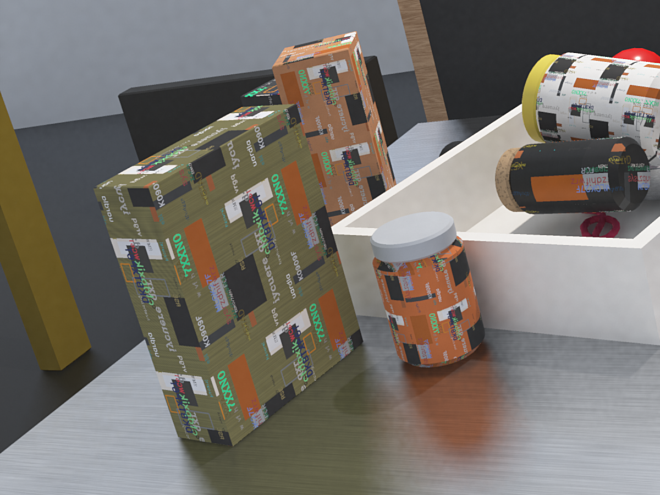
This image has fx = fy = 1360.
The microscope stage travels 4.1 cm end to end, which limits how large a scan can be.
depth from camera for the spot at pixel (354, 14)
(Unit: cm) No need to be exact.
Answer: Approx. 469 cm
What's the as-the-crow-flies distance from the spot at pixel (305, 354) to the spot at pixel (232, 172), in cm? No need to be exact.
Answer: Approx. 16 cm
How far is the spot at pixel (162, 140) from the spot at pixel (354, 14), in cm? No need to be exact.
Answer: Approx. 138 cm
